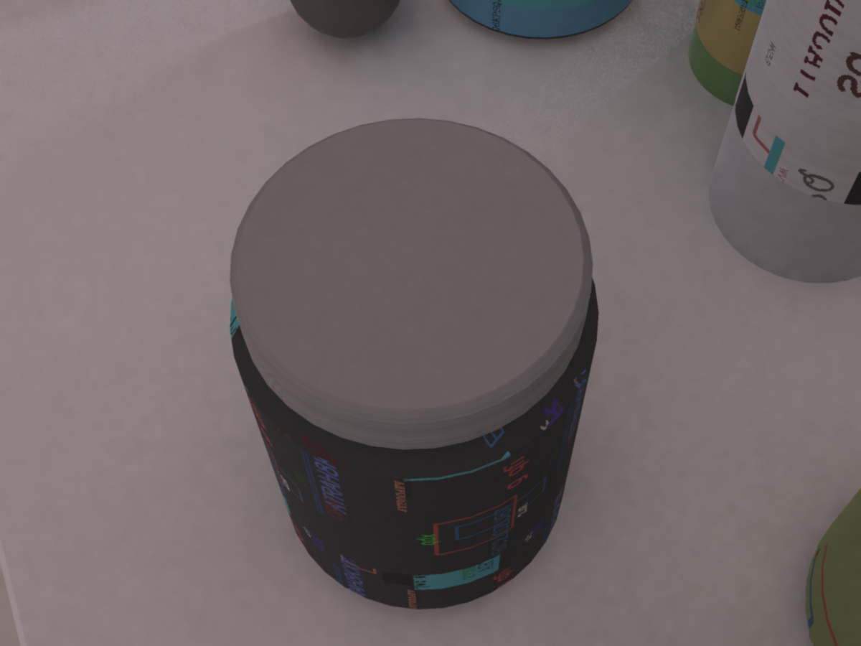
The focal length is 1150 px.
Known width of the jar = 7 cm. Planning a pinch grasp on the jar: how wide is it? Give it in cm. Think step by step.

Actual size ≈ 7.0 cm (given)
So the width is 7.0 cm.
